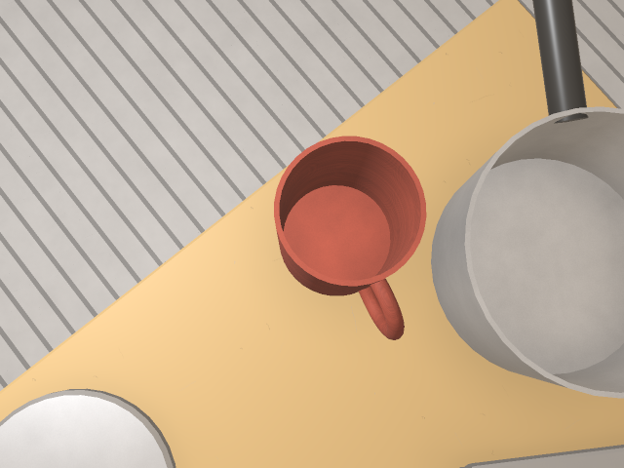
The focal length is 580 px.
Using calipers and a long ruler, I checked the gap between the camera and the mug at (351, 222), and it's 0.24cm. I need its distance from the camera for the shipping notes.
It looks closer to 42.8cm, so I'd double-check that 0.24cm.
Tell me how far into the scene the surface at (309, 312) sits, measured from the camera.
42.1cm.
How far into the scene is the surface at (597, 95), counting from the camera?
45.4cm.
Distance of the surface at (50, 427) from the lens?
39cm.
